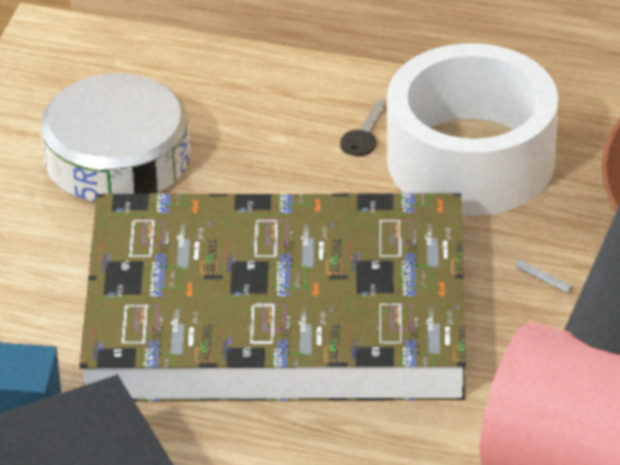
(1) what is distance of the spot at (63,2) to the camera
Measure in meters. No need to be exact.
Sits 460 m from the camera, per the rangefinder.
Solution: 460 m can't be right. It looks like about 3.4 m.
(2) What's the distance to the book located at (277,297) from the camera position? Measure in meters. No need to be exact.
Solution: approx. 1.8 m
